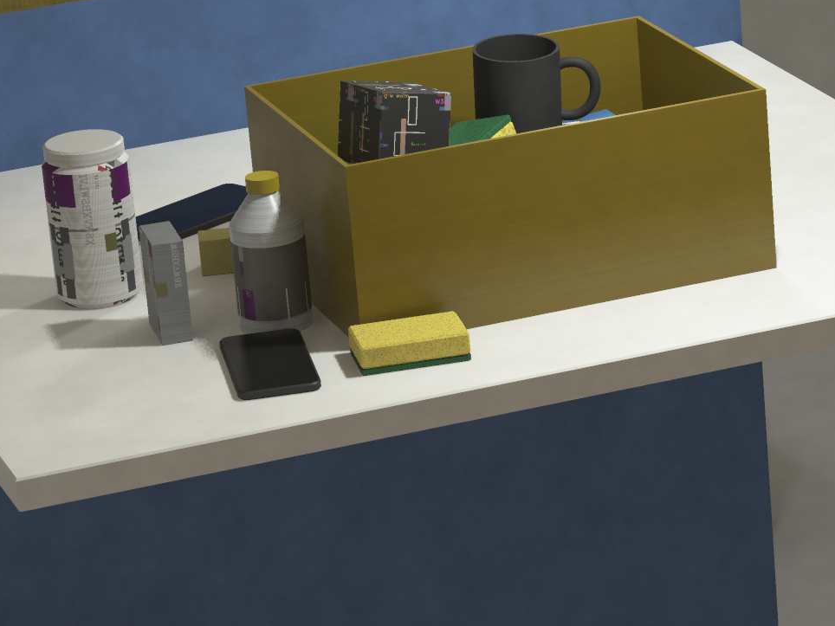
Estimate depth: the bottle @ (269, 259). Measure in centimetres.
371 cm
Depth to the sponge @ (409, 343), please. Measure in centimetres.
362 cm
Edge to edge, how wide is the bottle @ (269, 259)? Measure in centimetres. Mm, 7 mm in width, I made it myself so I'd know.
That 7 mm doesn't fit this picture. I'd estimate 7 cm.
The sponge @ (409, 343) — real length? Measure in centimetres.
10 cm
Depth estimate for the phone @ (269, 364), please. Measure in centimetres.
365 cm
